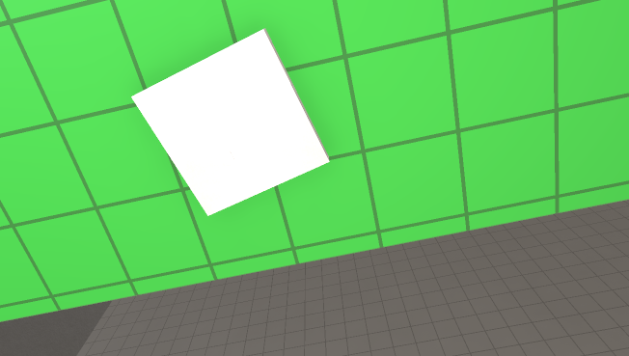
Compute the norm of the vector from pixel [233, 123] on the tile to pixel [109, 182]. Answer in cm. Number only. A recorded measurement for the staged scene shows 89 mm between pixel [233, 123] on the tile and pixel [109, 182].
8.9
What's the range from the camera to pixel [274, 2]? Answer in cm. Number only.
21.3
